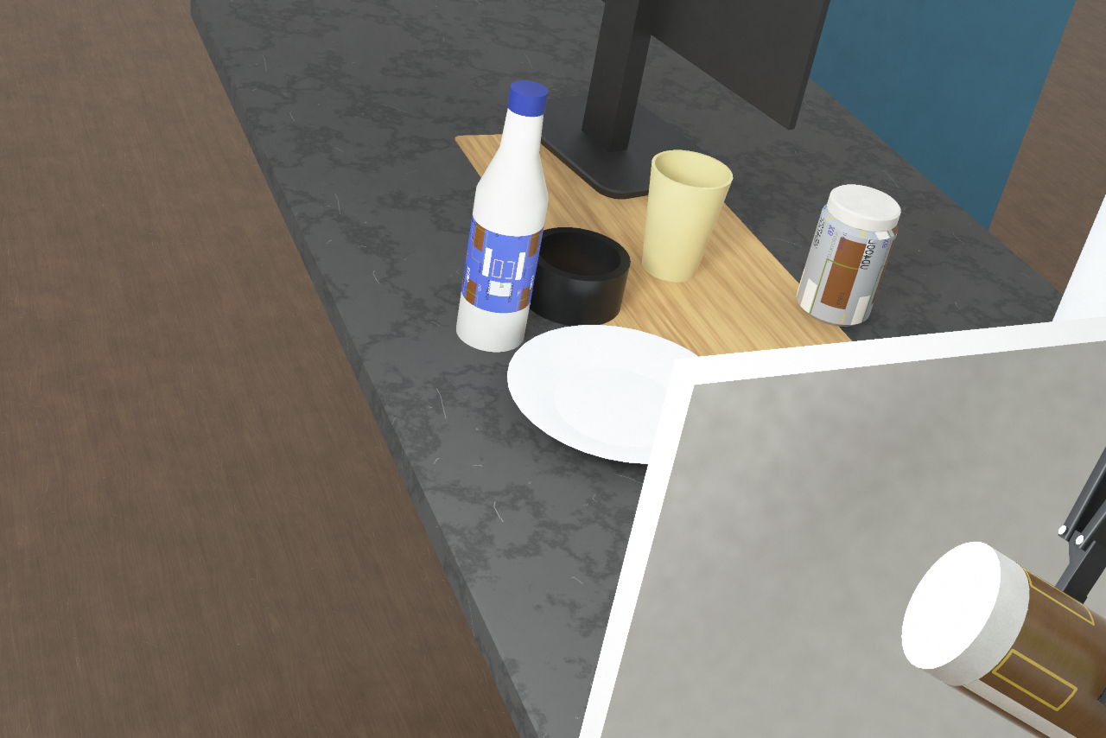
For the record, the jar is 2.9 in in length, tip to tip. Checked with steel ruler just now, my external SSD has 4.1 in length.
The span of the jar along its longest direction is 2.9 in.
